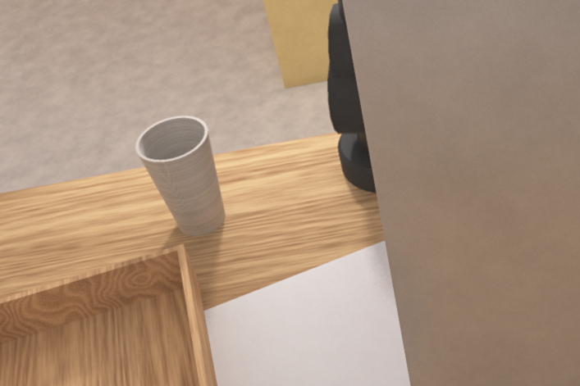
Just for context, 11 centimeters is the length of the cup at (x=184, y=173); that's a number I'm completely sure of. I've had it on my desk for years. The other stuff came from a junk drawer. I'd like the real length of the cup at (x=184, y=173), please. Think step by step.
Real size = 11.0 cm (your figure)
No estimate is needed, so the answer is 11.0 cm.
